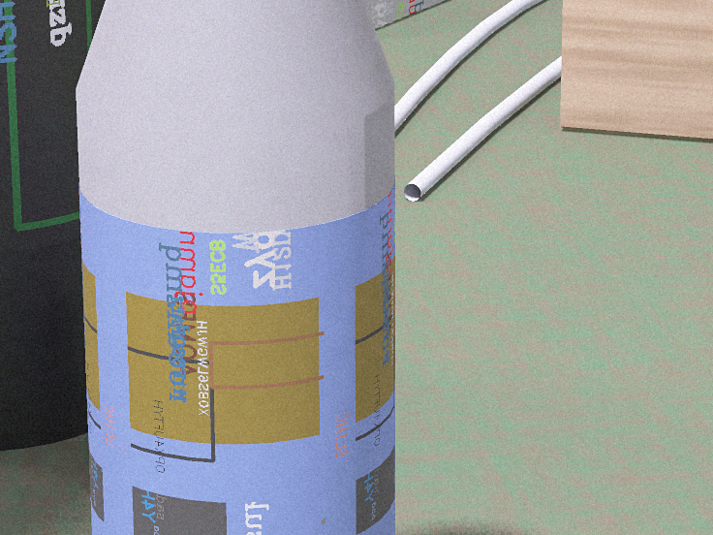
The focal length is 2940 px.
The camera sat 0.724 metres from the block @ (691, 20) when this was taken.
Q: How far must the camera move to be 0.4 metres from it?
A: 0.324 metres
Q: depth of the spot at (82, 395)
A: Roughly 0.563 metres
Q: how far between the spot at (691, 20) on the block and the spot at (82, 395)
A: Roughly 0.226 metres
